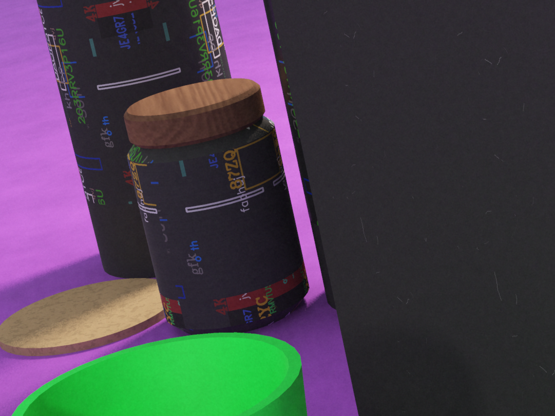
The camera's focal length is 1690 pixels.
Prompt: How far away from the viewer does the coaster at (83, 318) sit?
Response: 804mm

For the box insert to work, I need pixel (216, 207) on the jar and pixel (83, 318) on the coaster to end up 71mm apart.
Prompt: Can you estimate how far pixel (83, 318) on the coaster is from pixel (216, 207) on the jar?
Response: 114mm

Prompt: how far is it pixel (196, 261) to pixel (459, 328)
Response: 277mm

